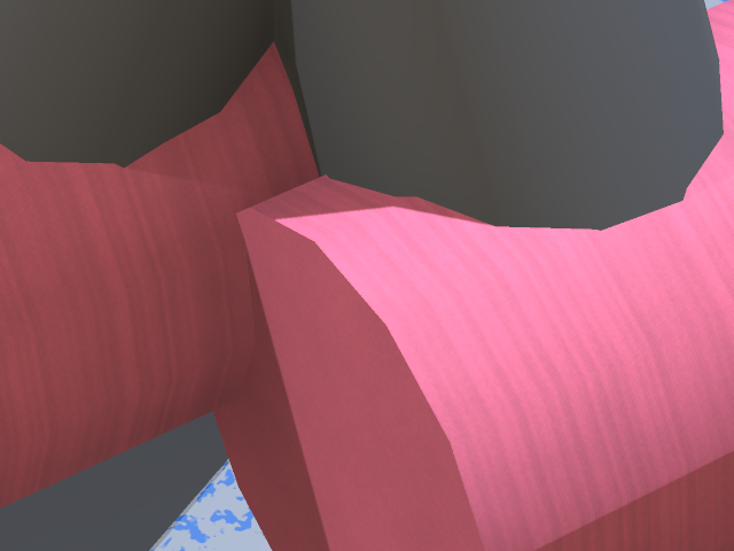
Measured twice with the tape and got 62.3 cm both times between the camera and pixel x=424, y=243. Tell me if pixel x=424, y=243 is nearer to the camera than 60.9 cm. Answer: no
